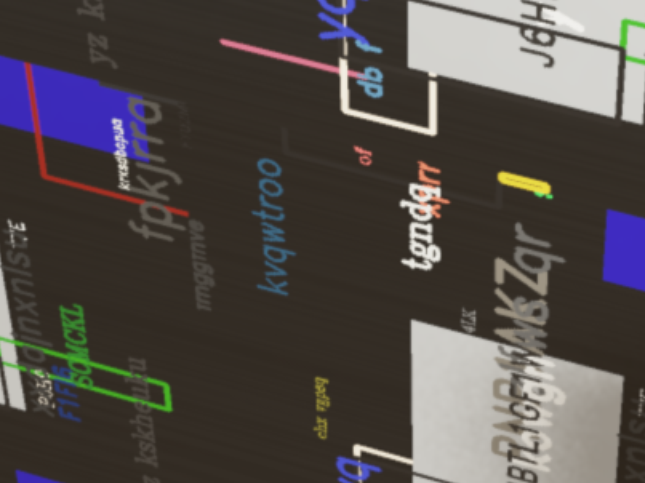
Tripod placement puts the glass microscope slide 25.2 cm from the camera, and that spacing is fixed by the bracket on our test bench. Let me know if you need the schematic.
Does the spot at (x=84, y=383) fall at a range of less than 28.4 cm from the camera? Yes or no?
No.
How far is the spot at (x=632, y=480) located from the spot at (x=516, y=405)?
1.6 cm.
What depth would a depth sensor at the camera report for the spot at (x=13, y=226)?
32.3 cm.
